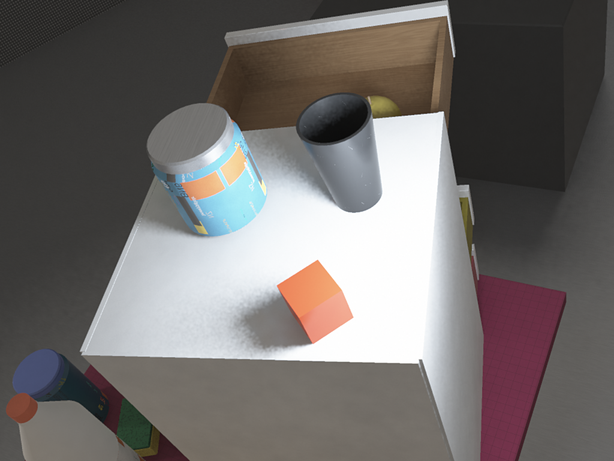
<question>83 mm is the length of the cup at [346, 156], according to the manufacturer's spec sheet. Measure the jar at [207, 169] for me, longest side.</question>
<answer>97 mm.</answer>
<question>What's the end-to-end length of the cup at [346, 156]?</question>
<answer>83 mm.</answer>
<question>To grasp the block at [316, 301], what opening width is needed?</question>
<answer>33 mm.</answer>
